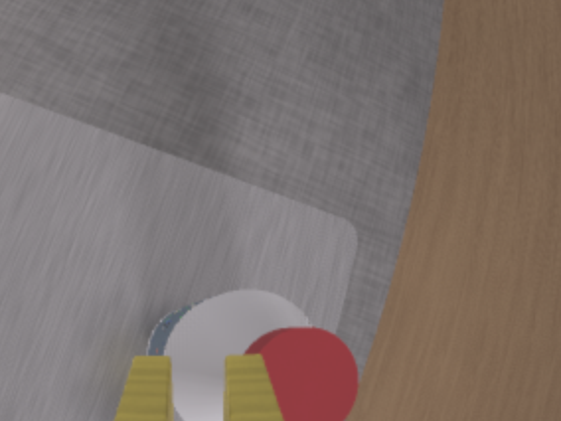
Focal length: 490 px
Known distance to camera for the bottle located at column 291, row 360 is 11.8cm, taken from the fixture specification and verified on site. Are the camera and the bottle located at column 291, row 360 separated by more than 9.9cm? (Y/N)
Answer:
Y
